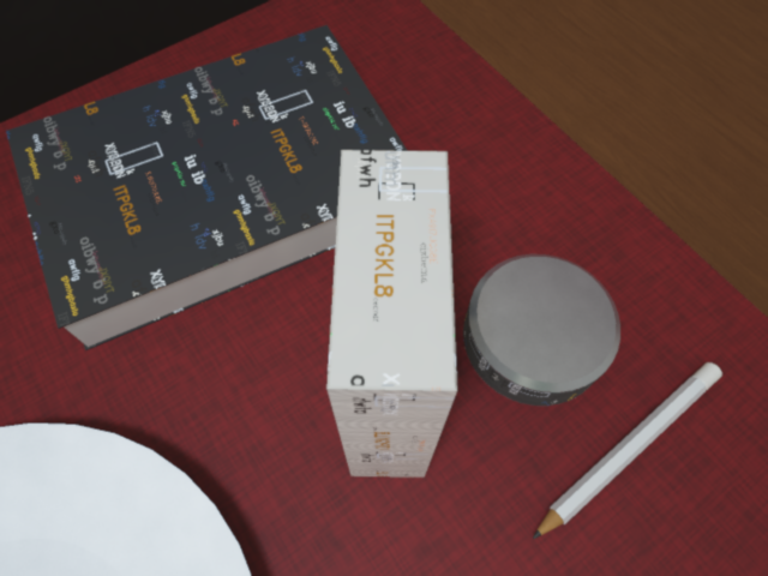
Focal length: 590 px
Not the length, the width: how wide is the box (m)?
0.039 metres
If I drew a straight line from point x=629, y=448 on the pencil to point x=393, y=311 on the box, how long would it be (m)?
0.201 metres
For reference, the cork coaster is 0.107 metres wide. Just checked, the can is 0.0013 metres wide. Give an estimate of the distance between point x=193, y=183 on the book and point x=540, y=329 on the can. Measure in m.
0.228 metres
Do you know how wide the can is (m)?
I think there's been a mix-up: it looks like 0.082 metres, not 0.0013 metres.
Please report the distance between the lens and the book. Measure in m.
0.372 metres
